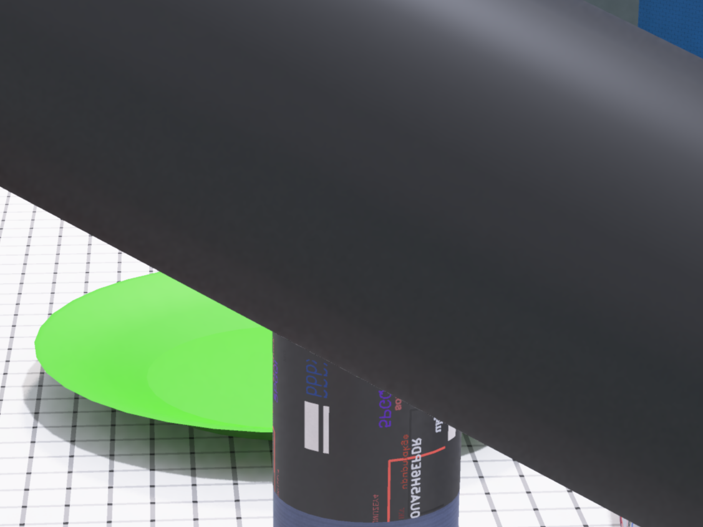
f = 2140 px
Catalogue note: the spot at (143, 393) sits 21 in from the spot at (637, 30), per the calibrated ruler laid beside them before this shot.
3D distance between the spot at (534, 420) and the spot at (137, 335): 23 in
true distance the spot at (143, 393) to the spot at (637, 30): 21 in
